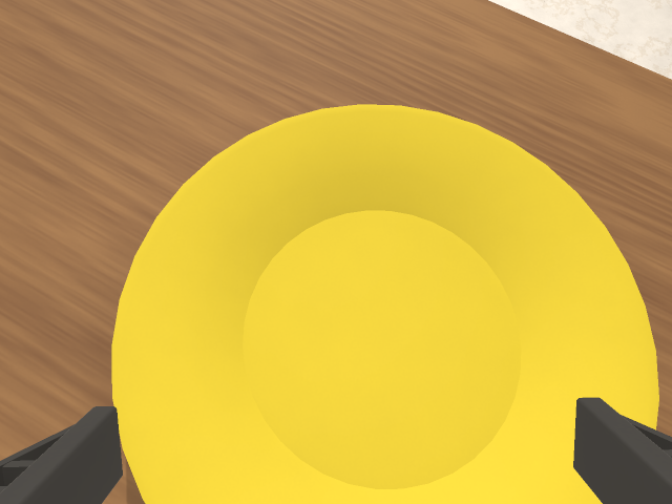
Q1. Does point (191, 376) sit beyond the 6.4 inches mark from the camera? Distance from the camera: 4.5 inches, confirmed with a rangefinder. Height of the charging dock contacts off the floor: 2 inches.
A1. no

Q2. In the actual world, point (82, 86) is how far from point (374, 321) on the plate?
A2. 4.5 inches

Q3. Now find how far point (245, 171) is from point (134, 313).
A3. 1.8 inches

